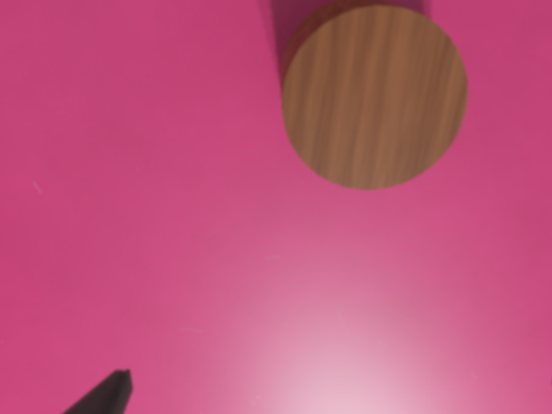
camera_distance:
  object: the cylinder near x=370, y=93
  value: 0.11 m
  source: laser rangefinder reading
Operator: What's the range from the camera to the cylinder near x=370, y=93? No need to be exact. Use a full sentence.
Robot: In camera coordinates, the cylinder near x=370, y=93 has a depth of 0.11 m.
